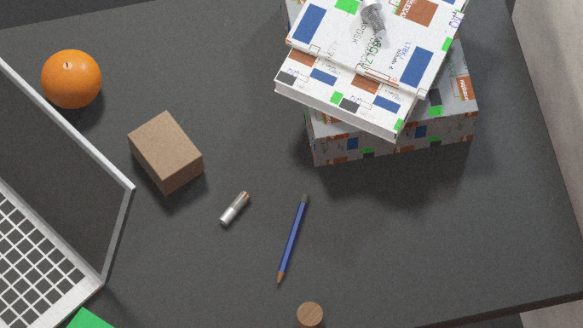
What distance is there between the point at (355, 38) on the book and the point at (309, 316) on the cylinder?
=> 1.2 feet
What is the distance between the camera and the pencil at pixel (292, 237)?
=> 6.7 feet
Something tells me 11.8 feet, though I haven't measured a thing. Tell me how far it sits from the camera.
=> 6.7 feet
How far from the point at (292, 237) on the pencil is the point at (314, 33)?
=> 0.9 feet
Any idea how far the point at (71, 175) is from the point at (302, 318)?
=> 1.1 feet
